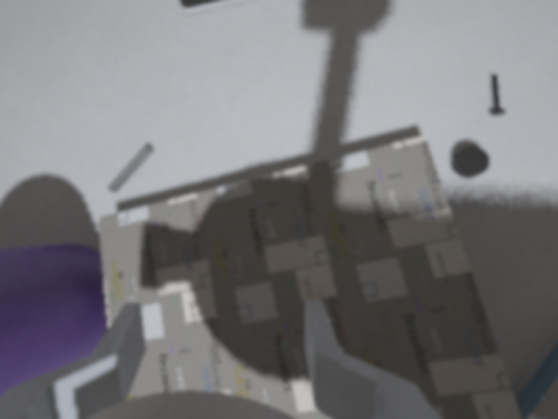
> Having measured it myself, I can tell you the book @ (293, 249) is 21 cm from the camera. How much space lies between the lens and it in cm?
21
